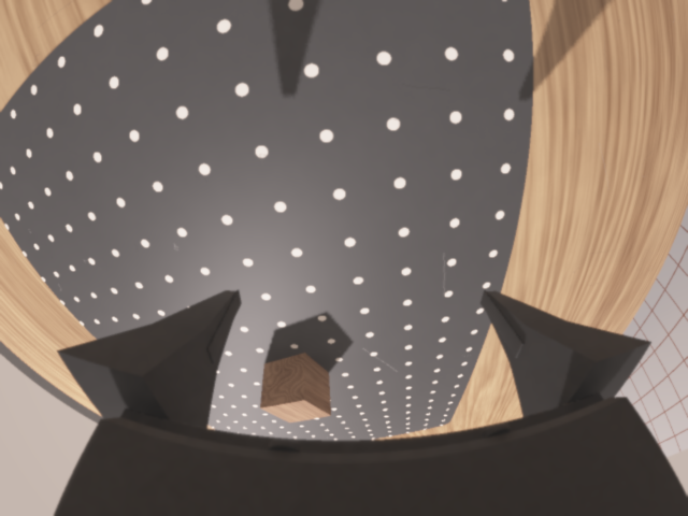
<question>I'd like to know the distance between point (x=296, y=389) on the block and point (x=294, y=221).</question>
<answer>4.4 inches.</answer>
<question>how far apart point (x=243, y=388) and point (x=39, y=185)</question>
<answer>8.7 inches.</answer>
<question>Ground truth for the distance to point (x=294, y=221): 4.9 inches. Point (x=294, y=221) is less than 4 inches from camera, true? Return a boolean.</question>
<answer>False</answer>
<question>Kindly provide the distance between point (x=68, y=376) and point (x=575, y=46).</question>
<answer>22.6 inches.</answer>
